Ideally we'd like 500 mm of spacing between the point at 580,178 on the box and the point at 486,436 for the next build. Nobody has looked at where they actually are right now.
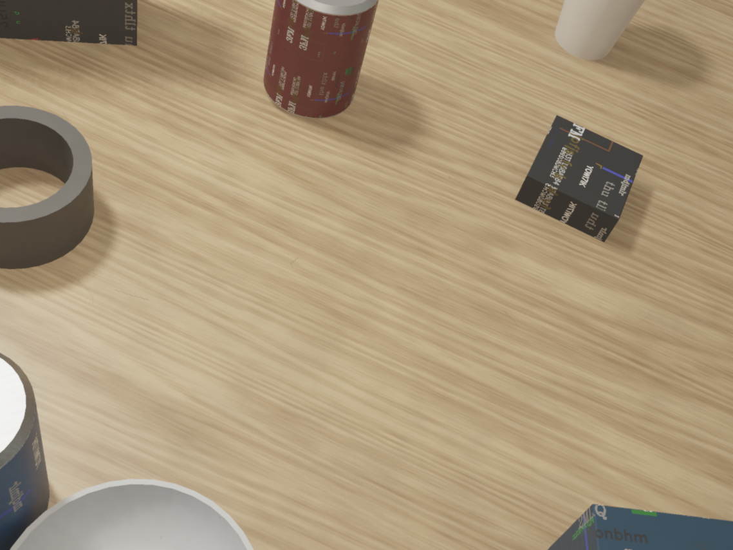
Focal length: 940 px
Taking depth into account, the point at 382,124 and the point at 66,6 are 256 mm apart.
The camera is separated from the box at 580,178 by 723 mm.
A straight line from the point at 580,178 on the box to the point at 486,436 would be 230 mm long.
